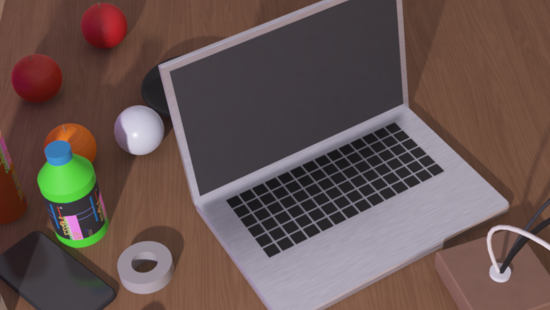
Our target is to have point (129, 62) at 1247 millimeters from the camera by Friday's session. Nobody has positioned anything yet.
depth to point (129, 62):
1417 millimeters
